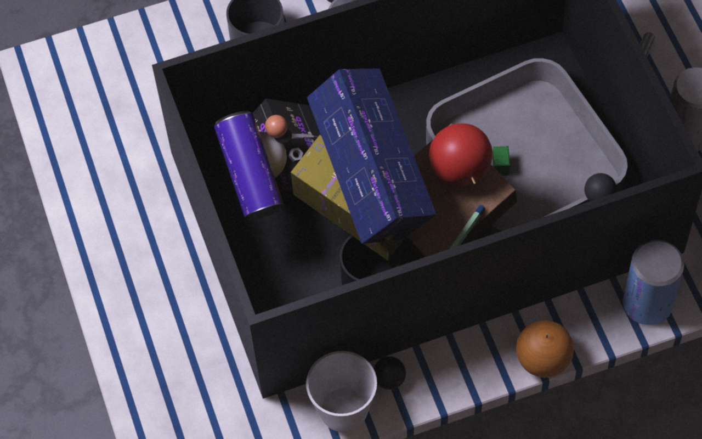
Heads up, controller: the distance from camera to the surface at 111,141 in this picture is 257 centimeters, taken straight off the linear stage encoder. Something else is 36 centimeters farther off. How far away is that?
293 centimeters.
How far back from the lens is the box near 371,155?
~224 centimeters.
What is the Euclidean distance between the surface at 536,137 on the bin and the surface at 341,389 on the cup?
~47 centimeters.
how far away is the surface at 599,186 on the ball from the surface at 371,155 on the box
~35 centimeters.
